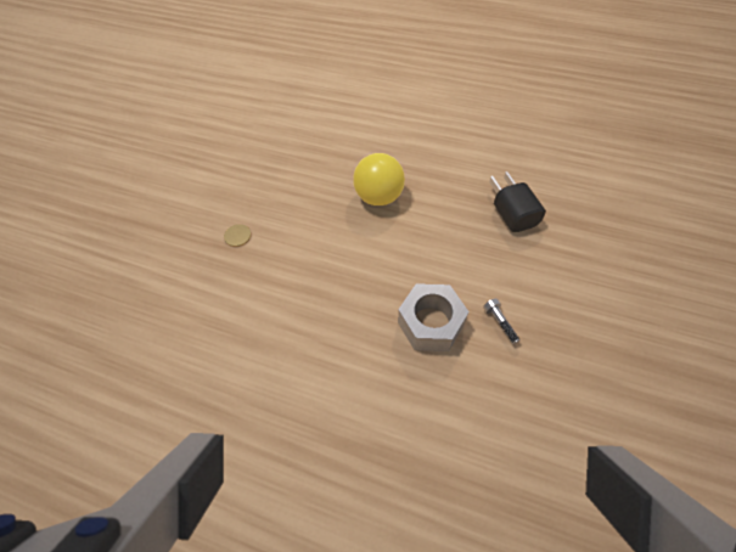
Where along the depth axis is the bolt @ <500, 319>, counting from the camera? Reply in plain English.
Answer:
About 30.5 cm.
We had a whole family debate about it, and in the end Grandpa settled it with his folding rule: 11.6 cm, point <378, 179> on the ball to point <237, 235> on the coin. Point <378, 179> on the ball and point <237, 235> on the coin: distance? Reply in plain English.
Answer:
11.6 cm, going by the figure you gave.
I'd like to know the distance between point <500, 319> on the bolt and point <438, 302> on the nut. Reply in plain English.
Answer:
4.1 cm
